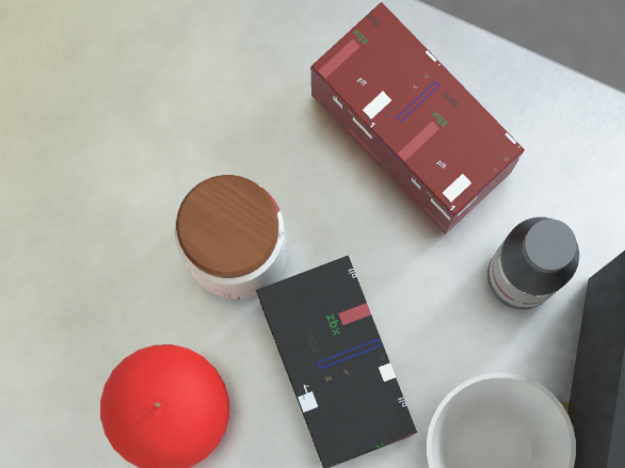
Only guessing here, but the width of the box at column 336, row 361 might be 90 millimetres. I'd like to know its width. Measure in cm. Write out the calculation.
Distance from the camera ≈ 92.3 cm
Opposite edges: (289, 380), (382, 344)
Apparent span = √((382 − 289)² + (380 − 344)²) = 100 px
Focal length ≈ 1510 px
Actual span = distance from the camera × apparent span ÷ focal length = 92.3 × 100 ÷ 1510 = 6.1 cm
